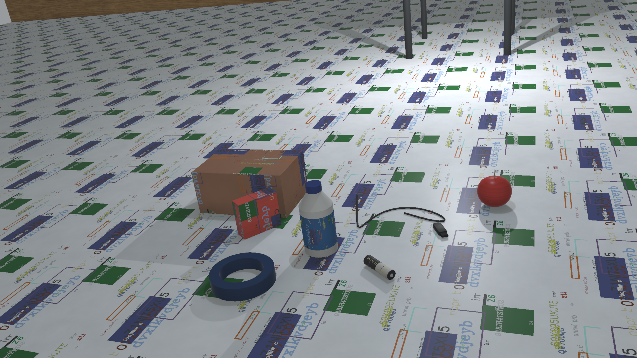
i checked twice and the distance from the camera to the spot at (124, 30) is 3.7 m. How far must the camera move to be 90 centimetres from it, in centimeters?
280 centimetres

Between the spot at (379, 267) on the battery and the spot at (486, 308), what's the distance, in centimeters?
16.7 centimetres

